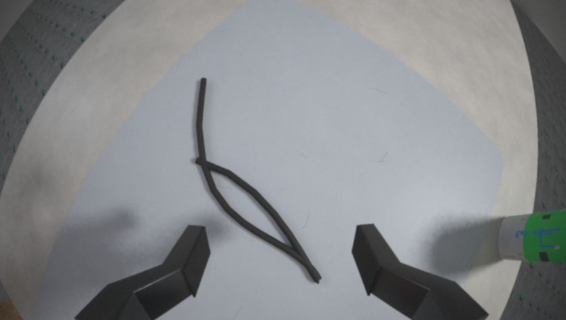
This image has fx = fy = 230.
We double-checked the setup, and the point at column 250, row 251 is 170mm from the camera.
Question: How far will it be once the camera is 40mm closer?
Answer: That comes to 130mm.

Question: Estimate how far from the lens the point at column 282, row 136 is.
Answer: That's 194mm.

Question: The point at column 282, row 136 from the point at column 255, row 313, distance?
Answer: It comes to 148mm.

